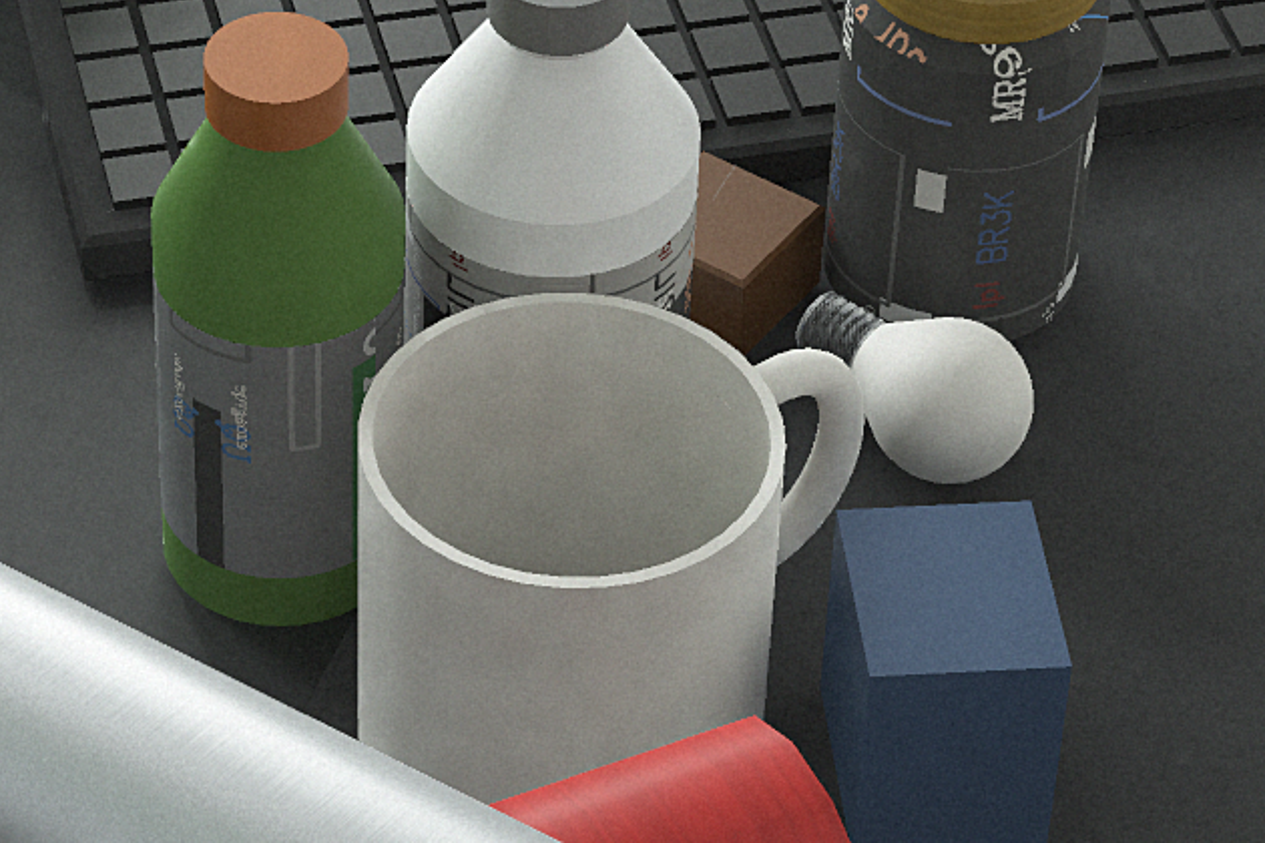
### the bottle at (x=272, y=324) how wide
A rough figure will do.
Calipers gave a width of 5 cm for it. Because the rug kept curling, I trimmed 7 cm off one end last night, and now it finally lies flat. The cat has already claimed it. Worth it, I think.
5 cm.

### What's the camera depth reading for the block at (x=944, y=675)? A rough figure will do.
92 cm.

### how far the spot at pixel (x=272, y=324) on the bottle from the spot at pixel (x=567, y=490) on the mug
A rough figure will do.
8 cm.

